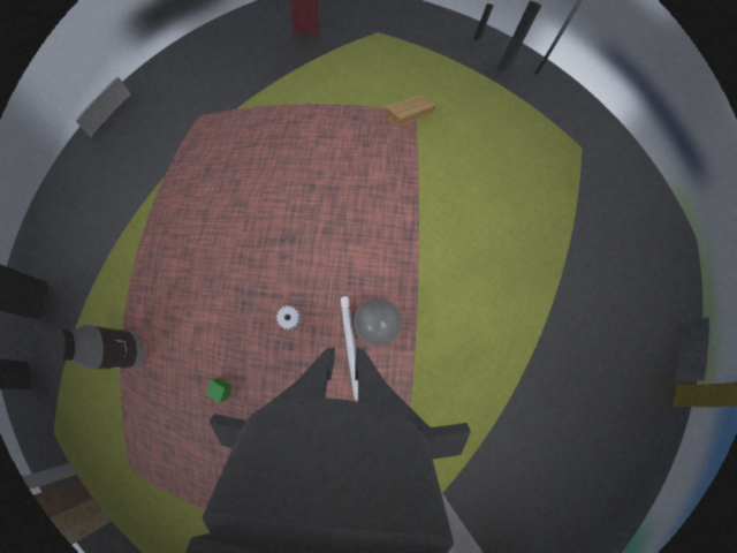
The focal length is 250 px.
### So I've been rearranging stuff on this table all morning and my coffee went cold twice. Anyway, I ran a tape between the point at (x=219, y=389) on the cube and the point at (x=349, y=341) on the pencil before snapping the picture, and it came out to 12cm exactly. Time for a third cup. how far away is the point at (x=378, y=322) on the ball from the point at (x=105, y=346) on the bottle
approx. 24.5cm

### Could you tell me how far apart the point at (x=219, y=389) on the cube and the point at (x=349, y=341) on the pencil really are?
12cm

